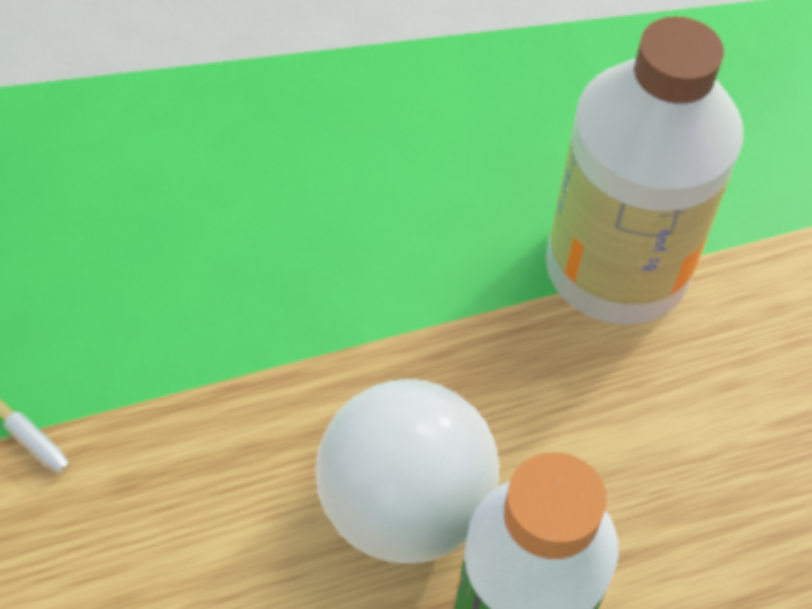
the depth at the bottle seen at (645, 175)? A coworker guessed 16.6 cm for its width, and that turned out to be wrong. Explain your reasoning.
Physical size ≈ 6.1 cm
Edge pixels: (569, 143), (722, 195)
Size in pixels = √((722 - 569)² + (195 - 143)²) = 162 px
Focal length ≈ 1370 px
Distance from the camera = focal length × physical size / size in pixels = 1370 × 6.1 / 162 = 51.6 cm
